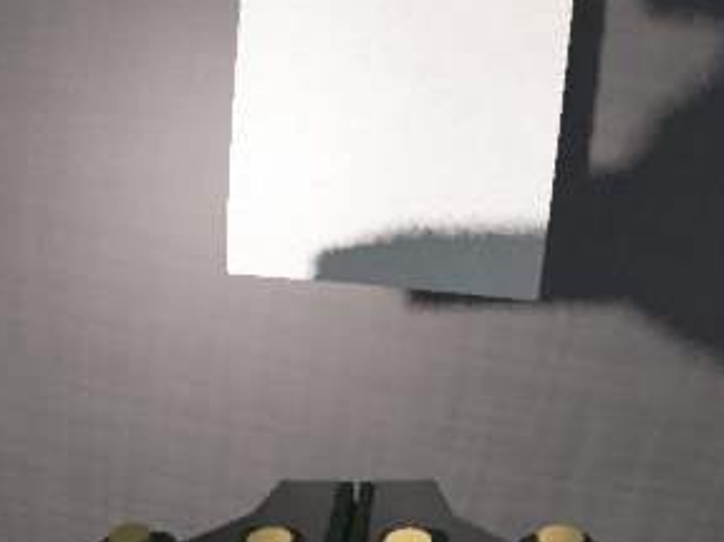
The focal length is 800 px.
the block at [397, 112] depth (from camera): 14.7 centimeters
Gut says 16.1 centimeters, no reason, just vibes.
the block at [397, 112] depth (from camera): 14.7 centimeters
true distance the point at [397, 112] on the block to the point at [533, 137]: 2.6 centimeters
